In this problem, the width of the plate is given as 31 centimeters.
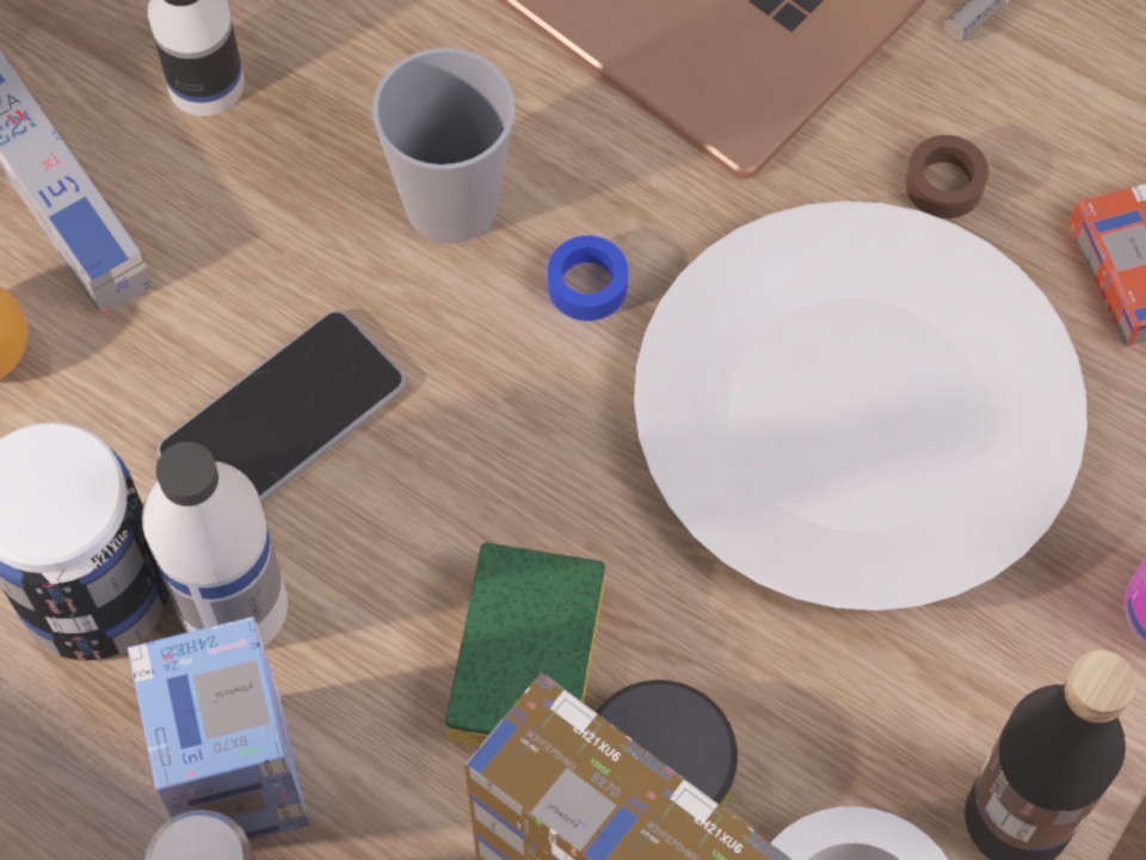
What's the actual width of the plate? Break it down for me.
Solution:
Actual span = 31.0 cm (your figure)
So the width is 31.0 cm.
